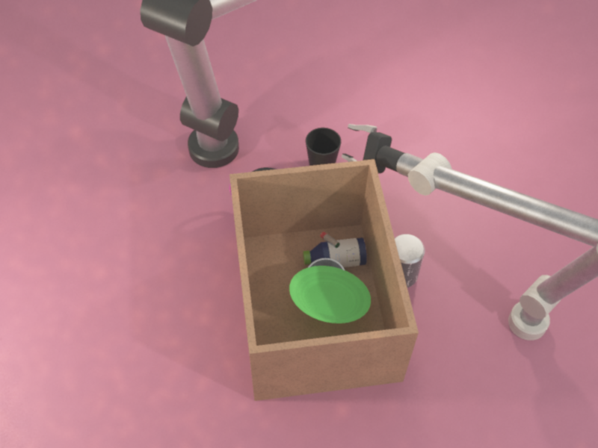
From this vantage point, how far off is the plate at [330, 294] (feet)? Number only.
5
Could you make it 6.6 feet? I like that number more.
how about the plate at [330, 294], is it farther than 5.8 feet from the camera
no
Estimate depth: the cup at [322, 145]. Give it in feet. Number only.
5.9
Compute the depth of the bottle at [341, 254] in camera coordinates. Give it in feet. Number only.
5.3
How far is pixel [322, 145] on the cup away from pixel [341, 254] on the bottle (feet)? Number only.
1
